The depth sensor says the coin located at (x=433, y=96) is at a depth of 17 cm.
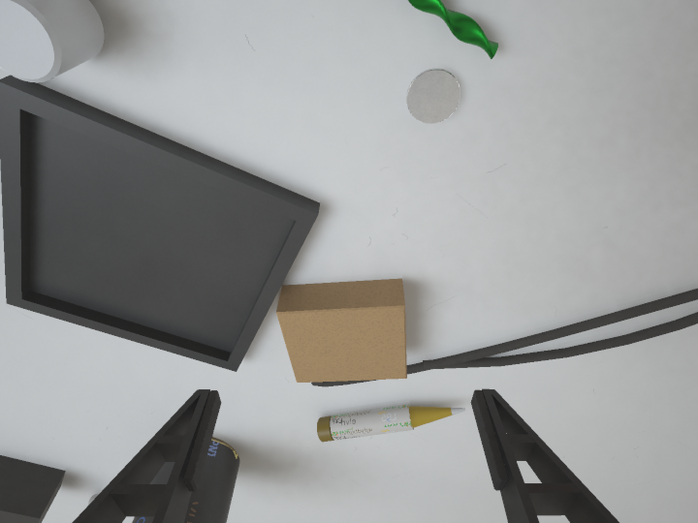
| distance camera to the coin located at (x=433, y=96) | 17 cm |
